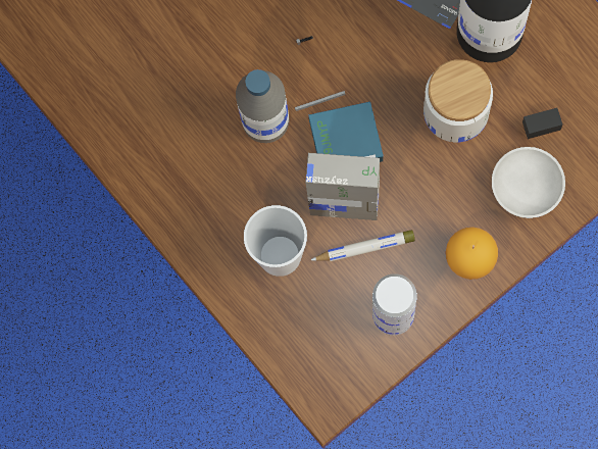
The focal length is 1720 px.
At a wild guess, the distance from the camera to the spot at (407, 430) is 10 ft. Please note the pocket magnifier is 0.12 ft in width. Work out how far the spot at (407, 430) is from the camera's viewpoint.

Roughly 9.6 ft from the viewpoint.

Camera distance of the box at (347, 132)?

It's roughly 7.3 ft from the lens.

